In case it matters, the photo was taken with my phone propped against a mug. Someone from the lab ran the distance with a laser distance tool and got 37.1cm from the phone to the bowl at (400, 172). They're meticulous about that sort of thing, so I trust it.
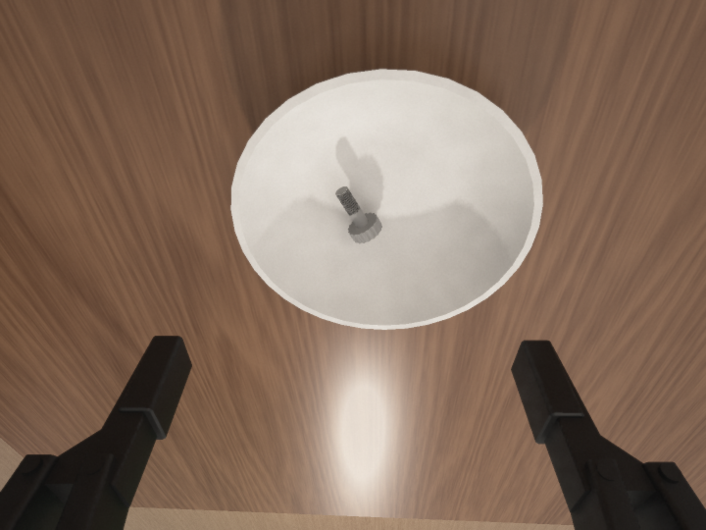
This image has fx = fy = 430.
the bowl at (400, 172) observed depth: 37.1cm
